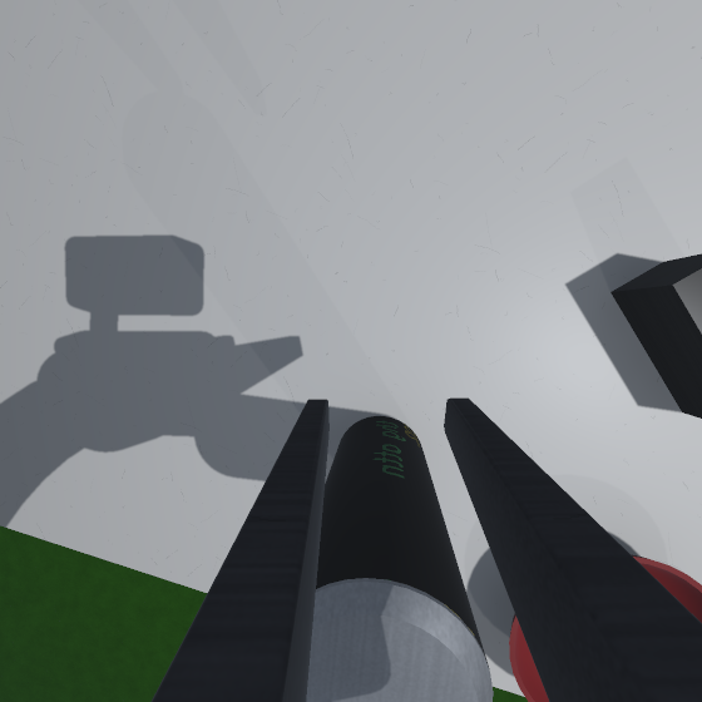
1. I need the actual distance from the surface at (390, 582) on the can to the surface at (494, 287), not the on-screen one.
About 0.163m.
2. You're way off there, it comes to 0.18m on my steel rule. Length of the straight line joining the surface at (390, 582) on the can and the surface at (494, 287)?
0.18m.
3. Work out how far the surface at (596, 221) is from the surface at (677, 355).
About 0.089m.
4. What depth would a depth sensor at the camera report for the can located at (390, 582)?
About 0.08m.
